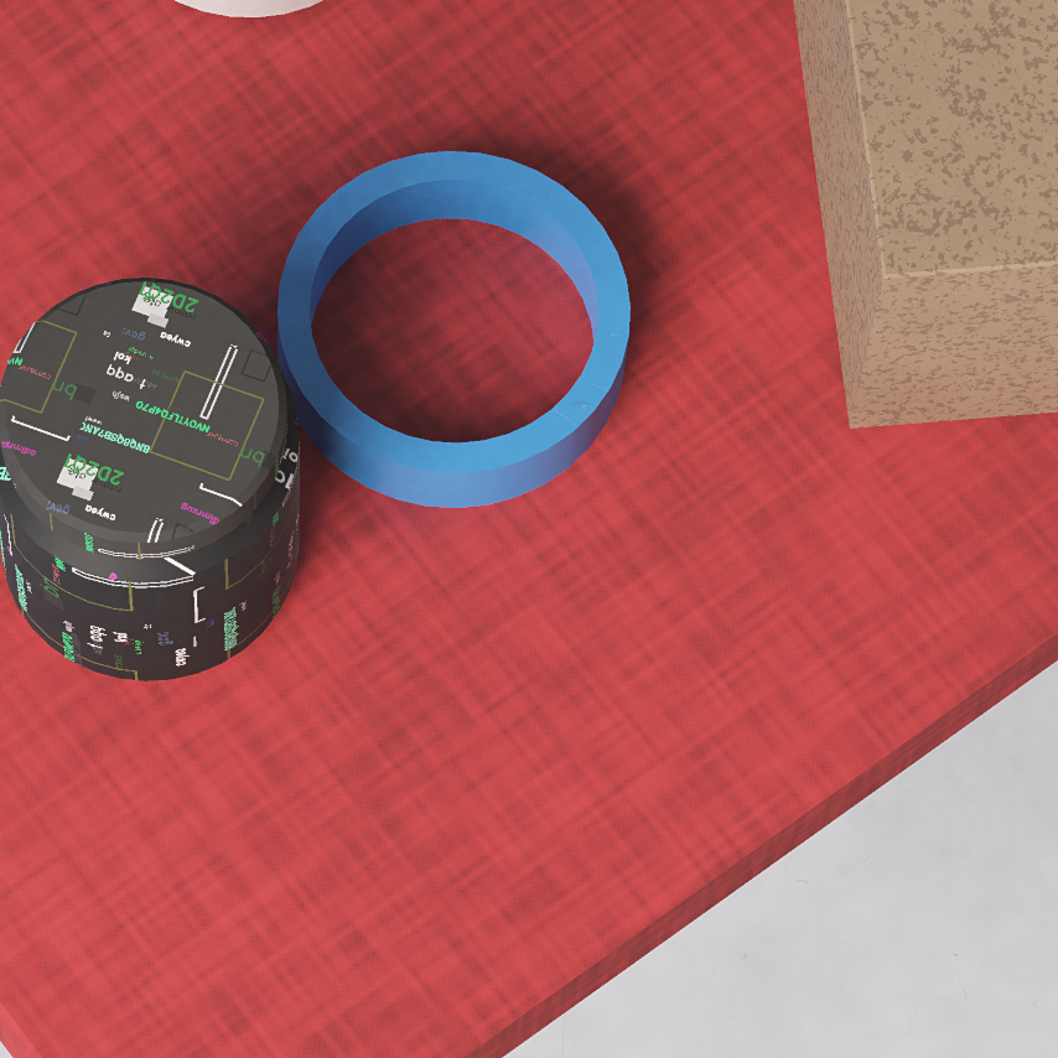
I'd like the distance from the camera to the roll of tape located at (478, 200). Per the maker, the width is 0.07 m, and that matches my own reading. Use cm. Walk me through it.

Real size = 7.0 cm (from the question)
Edges: (278, 329), (628, 329)
Size in pixels = 628 - 278 = 350 px
Focal length: about 5880 px
Depth = focal length * real size / size in pixels = 5880 * 7.0 / 350 = 117.6 cm
